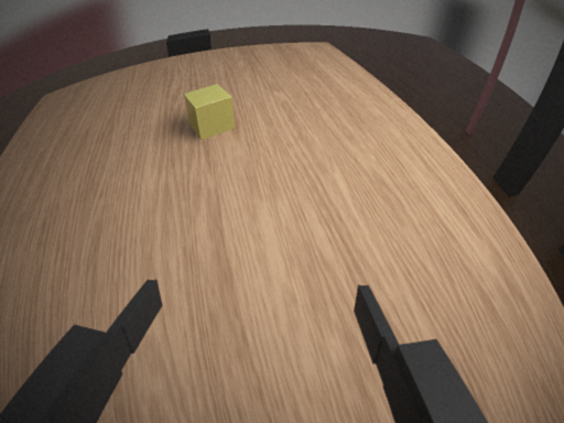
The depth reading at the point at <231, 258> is 11 in.
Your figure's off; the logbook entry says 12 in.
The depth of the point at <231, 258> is 12 in.
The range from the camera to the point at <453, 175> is 16 in.
